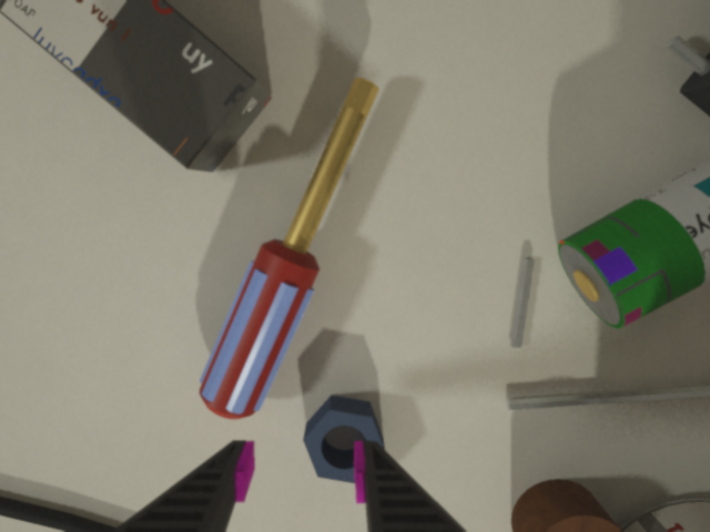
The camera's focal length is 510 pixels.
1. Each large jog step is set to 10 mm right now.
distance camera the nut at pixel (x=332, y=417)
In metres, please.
Approximately 0.177 meters.
